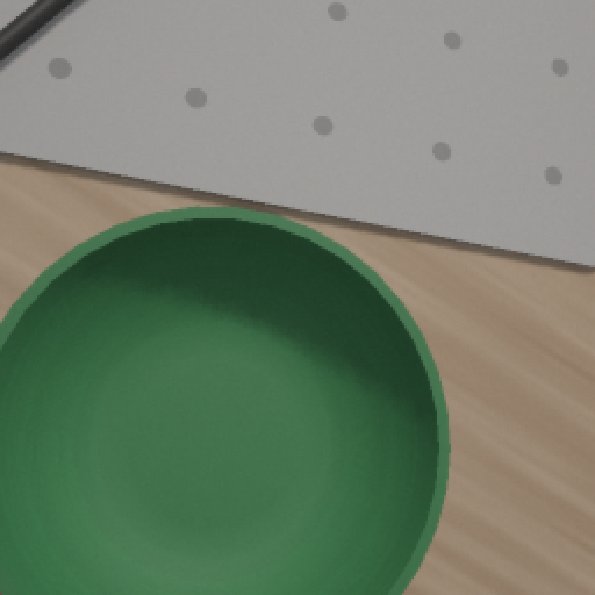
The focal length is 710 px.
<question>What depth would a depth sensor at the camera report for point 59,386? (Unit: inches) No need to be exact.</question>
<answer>7 inches</answer>
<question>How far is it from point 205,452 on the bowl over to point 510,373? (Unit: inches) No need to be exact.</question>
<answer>4 inches</answer>
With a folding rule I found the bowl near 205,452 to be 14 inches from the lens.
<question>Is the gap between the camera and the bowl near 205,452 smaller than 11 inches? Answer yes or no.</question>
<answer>No</answer>
